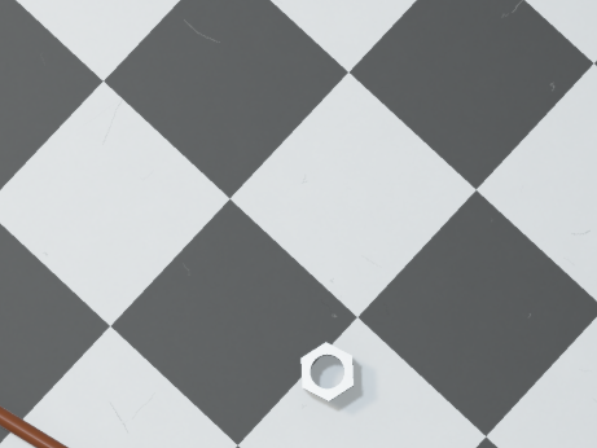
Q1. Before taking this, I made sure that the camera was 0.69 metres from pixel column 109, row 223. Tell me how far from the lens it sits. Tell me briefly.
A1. The stated value is 0.69 metres.

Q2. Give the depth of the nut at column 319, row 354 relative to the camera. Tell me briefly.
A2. Depth: 0.679 metres.

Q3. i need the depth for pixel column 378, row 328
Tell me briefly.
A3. Depth: 0.686 metres.

